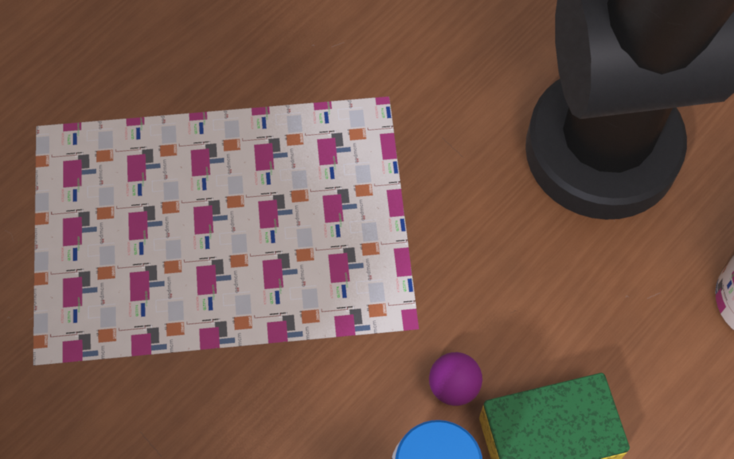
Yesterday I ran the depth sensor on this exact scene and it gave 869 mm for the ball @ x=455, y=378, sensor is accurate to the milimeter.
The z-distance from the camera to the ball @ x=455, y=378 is 869 mm.
